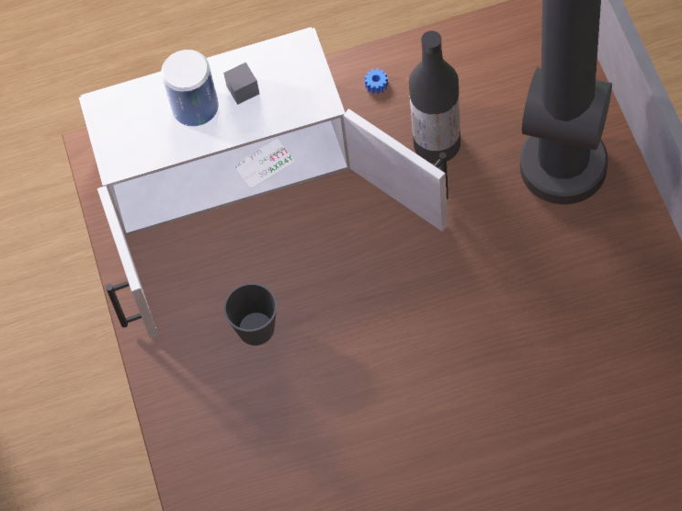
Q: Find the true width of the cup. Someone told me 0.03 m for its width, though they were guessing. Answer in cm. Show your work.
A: Depth ≈ 284.2 cm
Edges: (225, 314), (275, 314)
Size in pixels = 275 − 225 = 50 px
Focal length ≈ 1860 px
True size = depth × size in pixels ÷ focal length = 284.2 × 50 ÷ 1860 = 7.6 cm
